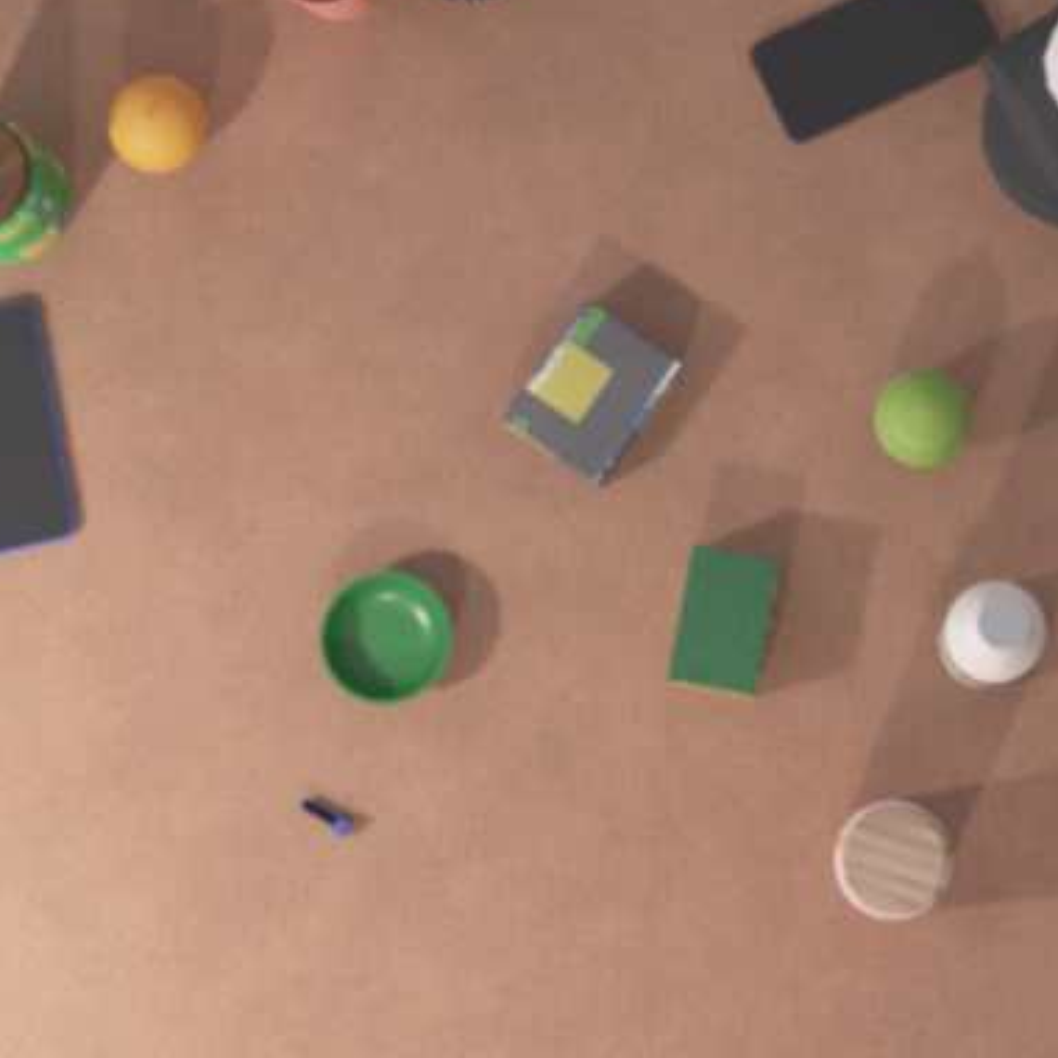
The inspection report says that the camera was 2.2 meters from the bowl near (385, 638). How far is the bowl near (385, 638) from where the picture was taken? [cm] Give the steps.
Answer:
Depth ≈ 220.0 cm, as given
So the depth is 220.0 cm.
